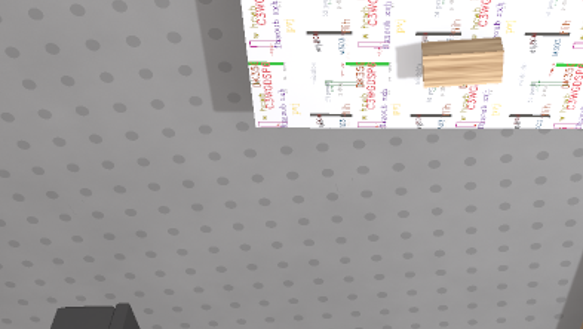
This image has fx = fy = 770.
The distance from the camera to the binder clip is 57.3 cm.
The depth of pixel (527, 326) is 58.1 cm.
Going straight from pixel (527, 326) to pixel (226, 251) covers 24 cm.
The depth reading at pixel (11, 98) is 44.7 cm.
